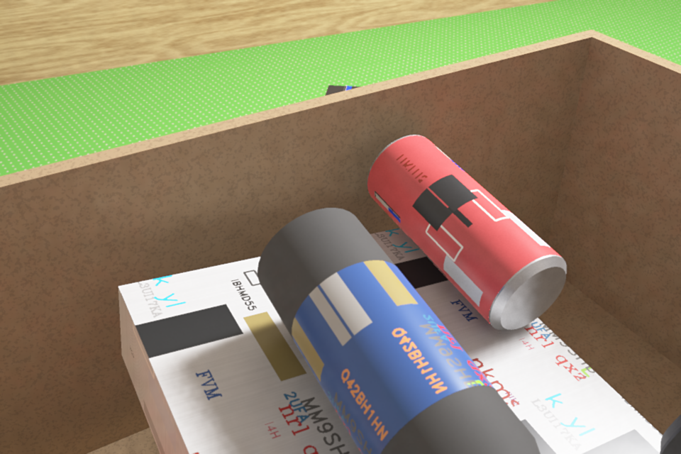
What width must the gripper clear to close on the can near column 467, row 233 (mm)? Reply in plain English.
Roughly 51 millimetres.

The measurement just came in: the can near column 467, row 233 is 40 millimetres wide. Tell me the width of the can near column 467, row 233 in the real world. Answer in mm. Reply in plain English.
Using the given value, 40 millimetres.

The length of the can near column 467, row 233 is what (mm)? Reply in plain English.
It's 108 millimetres long.

